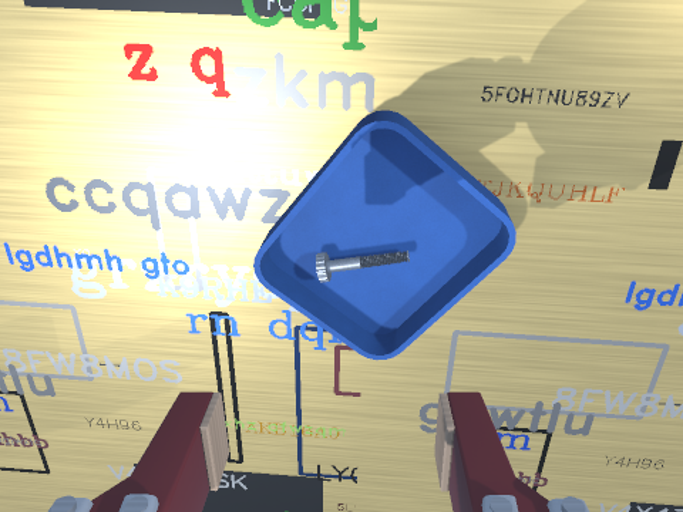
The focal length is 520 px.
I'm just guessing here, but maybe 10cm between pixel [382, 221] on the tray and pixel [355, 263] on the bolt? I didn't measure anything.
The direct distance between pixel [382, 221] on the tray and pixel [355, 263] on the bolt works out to 2.4cm.
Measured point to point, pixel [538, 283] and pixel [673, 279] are 6.4cm apart.
